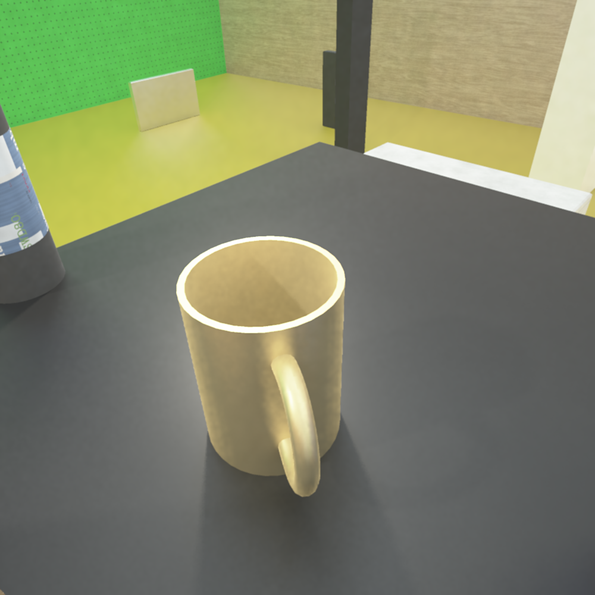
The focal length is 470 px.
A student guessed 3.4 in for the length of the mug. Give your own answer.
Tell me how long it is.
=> About 4.5 in.
